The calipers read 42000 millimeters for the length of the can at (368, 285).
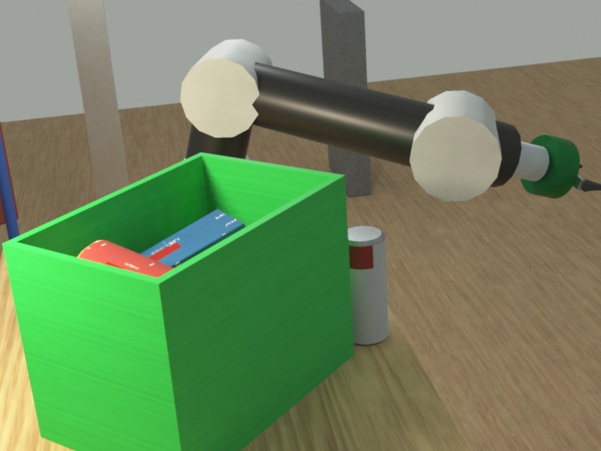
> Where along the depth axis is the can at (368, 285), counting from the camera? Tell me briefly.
About 1152 millimeters from the camera.
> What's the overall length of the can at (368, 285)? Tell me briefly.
It looks closer to 141 millimeters, so I'd double-check that 42000 millimeters.
